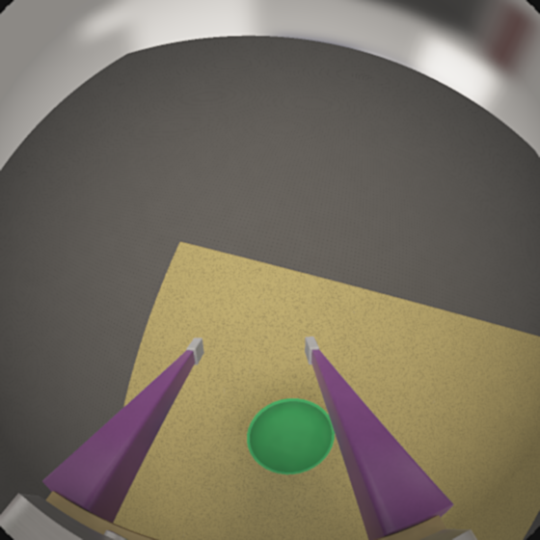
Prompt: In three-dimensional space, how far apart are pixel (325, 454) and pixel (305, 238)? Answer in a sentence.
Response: That's roughly 88.7cm.

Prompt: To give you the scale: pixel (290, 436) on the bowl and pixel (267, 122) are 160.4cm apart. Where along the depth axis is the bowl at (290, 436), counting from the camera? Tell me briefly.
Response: 20.6cm from the camera.

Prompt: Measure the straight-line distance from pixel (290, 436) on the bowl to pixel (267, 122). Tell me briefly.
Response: From what you told me, 160.4cm.

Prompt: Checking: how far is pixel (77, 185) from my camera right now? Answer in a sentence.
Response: It's 116cm away.

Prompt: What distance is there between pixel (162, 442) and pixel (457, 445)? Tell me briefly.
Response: 40.2cm

